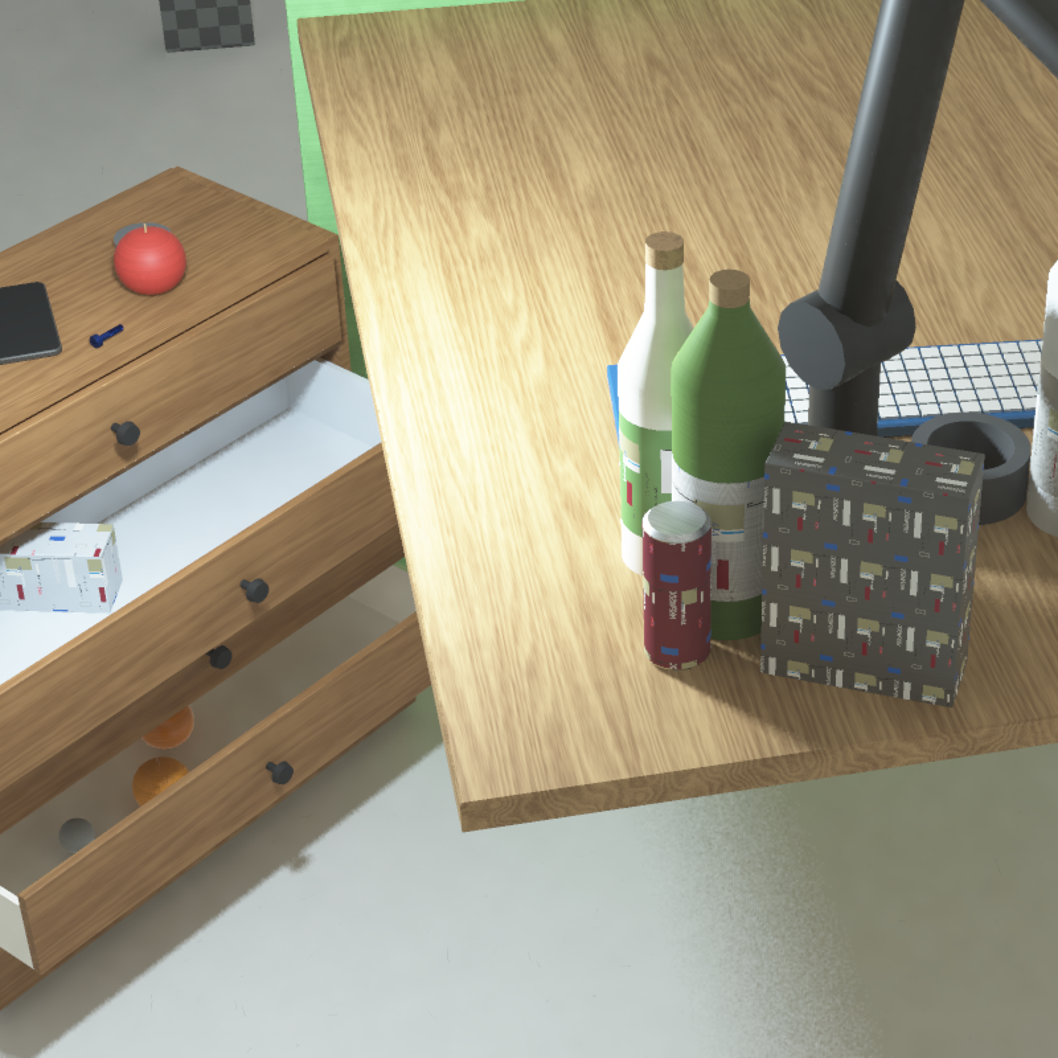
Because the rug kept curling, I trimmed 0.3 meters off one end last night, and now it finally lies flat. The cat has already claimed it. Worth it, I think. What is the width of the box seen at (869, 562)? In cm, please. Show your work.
Depth ≈ 190.3 cm
Edges: (764, 555), (973, 573)
Size in the image = √((973 − 764)² + (573 − 555)²) = 210 px
Focal length ≈ 2510 px
Physical size = depth × size in the image ÷ focal length = 190.3 × 210 ÷ 2510 = 15.9 cm
